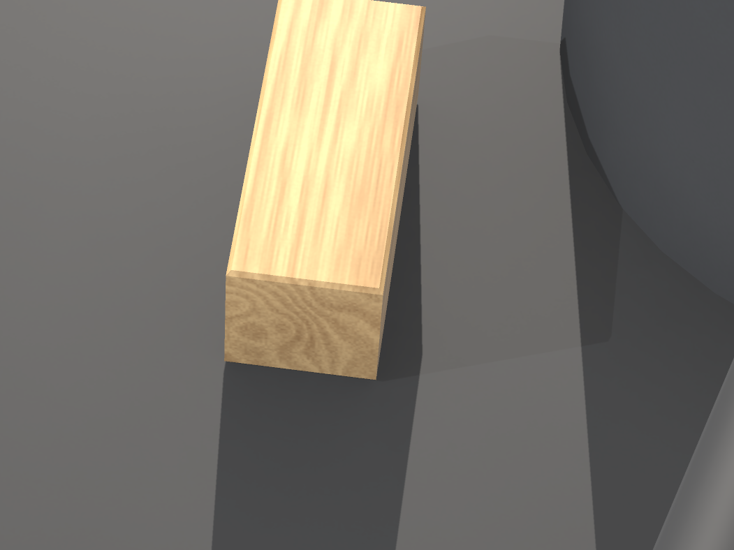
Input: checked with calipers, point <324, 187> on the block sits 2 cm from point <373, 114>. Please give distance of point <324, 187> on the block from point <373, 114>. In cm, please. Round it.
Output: 2 cm
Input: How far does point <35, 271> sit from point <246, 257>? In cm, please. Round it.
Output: 5 cm
